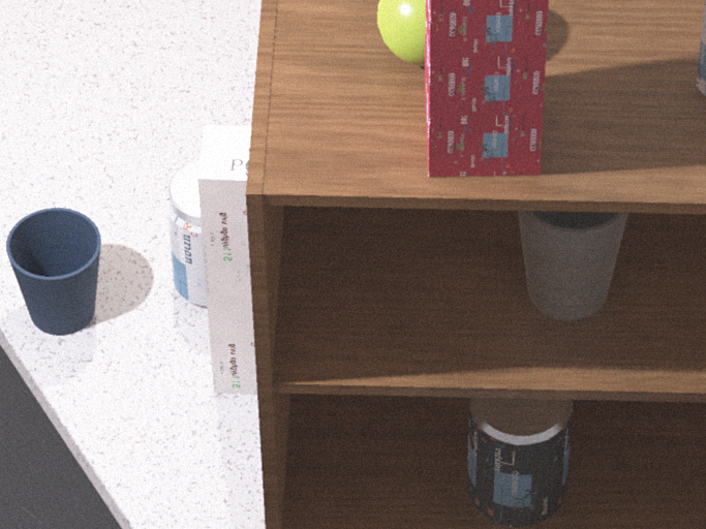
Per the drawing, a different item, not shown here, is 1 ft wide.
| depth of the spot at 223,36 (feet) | 9 |
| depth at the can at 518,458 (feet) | 7 |
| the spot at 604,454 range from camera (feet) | 8 |
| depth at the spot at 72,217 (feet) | 9 |
